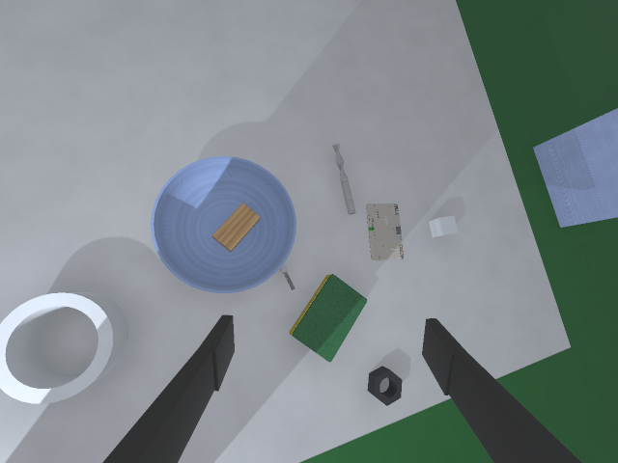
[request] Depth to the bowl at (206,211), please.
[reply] 392mm
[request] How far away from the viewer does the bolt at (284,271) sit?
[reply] 398mm
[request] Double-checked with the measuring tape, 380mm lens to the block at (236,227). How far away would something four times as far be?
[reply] 1520mm
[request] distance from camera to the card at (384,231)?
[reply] 453mm
